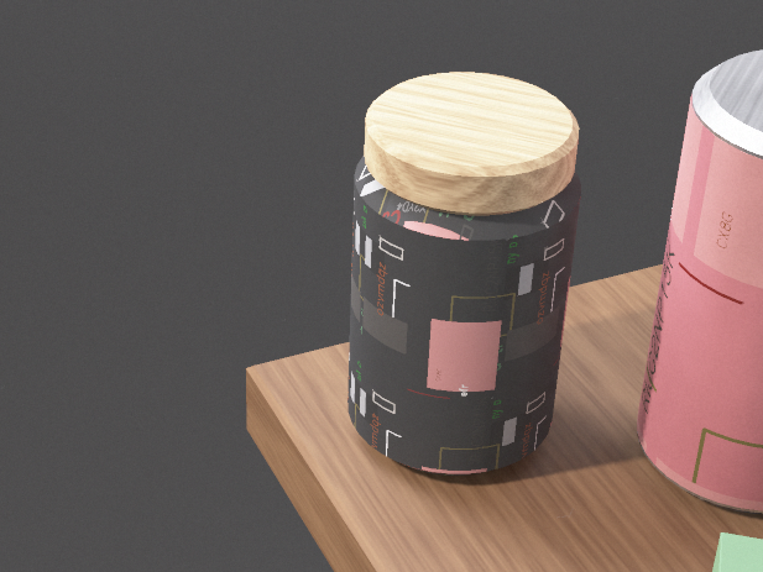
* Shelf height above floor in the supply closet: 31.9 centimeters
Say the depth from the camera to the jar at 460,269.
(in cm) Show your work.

Real size ≈ 11.7 cm
Edges: (431, 472), (481, 73)
Size in pixels = √((481 - 431)² + (472 - 73)²) = 402 px
Focal length ≈ 1540 px
Distance from the camera = focal length × real size / size in pixels = 1540 × 11.7 / 402 = 44.8 cm
